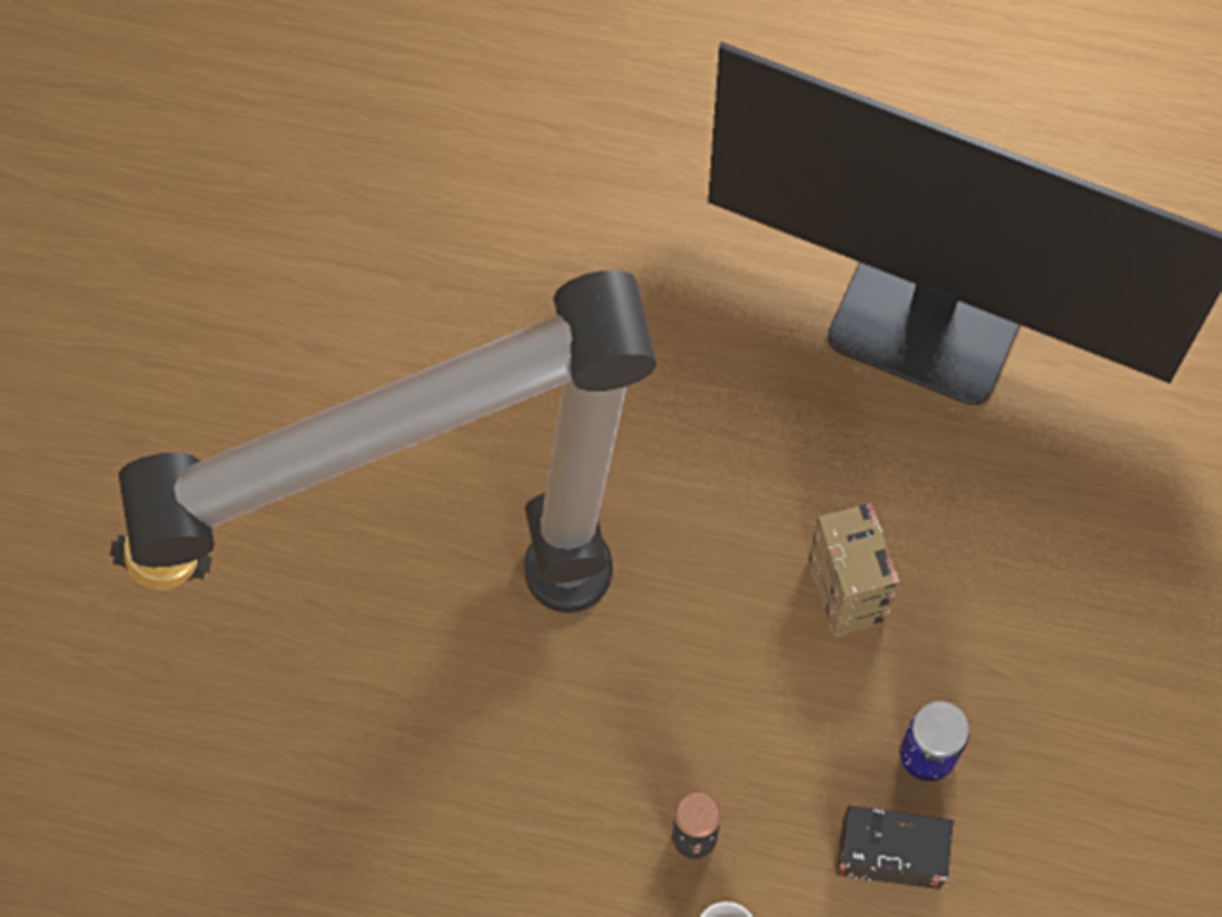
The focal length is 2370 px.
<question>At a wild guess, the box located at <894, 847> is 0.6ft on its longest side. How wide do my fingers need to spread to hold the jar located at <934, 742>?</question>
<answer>Looks like 0.2ft.</answer>
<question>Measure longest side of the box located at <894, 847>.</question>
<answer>I'd say 0.4ft.</answer>
